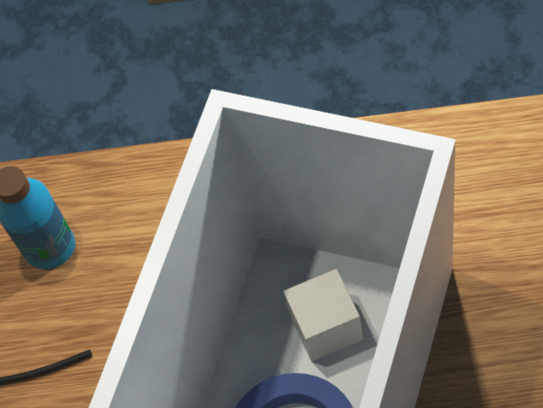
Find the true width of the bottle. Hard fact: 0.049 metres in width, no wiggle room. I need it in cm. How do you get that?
True size ≈ 4.9 cm (as stated)
No estimate is needed, so the answer is 4.9 cm.
